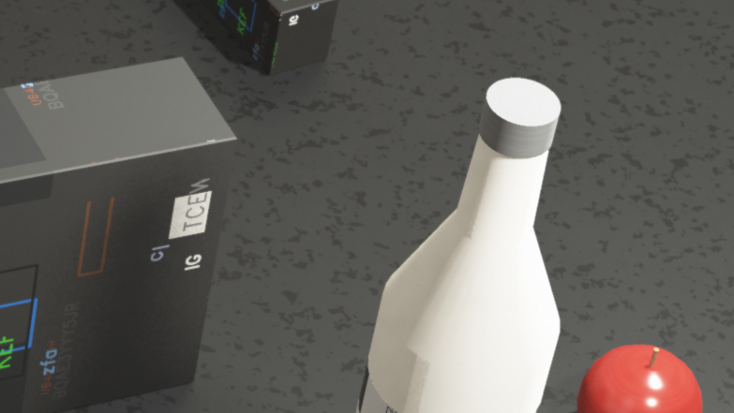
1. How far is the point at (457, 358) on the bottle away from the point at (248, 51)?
In the real scene, the point at (457, 358) on the bottle and the point at (248, 51) are separated by 0.48 meters, point to point.
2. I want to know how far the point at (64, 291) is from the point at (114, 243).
The direct distance between the point at (64, 291) and the point at (114, 243) works out to 0.03 meters.
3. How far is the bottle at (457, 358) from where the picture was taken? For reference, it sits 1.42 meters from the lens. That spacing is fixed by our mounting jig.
The bottle at (457, 358) has a depth from the camera of 1.42 meters.
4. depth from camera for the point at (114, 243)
The depth of the point at (114, 243) is 1.58 meters.
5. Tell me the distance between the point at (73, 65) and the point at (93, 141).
A straight line from the point at (73, 65) to the point at (93, 141) would be 0.31 meters long.
